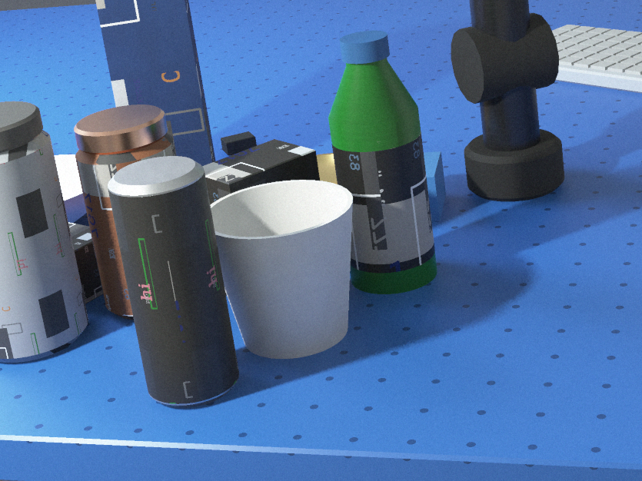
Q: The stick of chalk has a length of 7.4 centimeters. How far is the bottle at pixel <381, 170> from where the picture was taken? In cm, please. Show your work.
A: Actual size ~ 16.8 cm
Endpoints: (362, 32), (396, 293)
Size in the image = sqrt((396 - 362)**2 + (293 - 32)**2) = 263 px
Focal length ~ 1310 px
Depth = focal length * actual size / size in the image = 1310 * 16.8 / 263 = 83.7 cm
